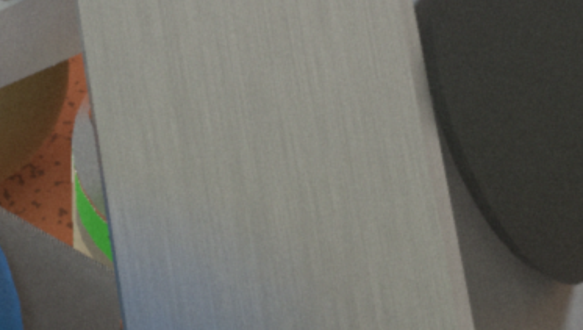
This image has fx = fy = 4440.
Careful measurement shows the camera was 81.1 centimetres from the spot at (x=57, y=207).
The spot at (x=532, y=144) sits 49.5 centimetres from the camera.
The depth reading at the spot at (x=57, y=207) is 81.1 centimetres.
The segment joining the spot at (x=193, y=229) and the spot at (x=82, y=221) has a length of 18.2 centimetres.
